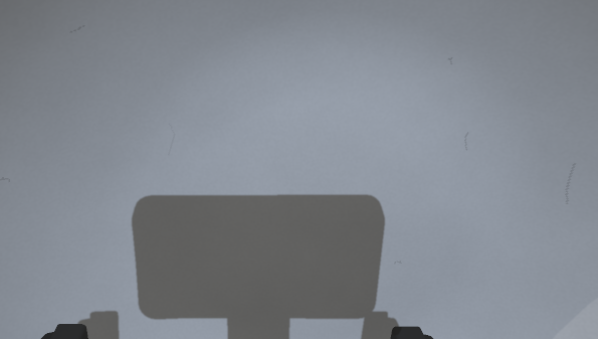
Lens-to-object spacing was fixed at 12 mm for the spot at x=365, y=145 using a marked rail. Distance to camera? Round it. That 12 mm doesn't fit this picture. I'd estimate 12 cm.
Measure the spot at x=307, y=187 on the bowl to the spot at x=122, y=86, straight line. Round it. Approx. 5 cm
